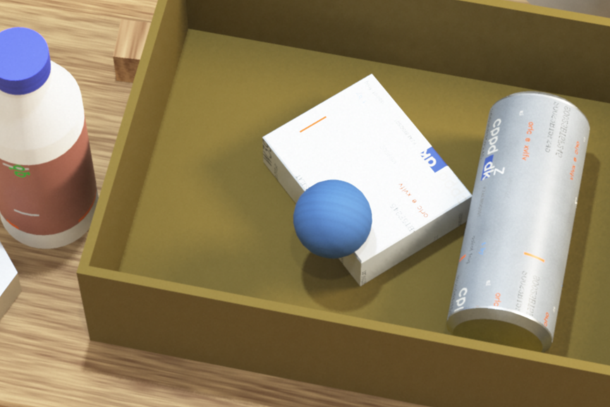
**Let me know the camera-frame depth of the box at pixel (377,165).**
113.8 cm

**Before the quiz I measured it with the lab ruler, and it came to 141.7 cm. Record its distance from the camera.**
141.7 cm

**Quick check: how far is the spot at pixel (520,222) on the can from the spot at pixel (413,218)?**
7.6 cm

